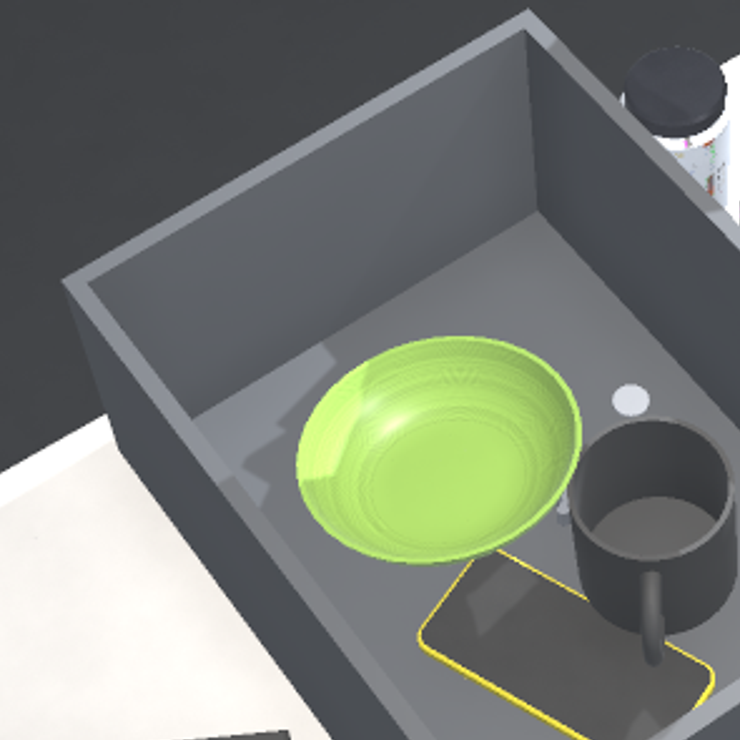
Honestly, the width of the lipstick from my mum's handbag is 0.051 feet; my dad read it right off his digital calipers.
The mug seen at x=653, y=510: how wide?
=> 0.3 feet
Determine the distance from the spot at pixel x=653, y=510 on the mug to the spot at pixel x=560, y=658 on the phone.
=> 0.3 feet
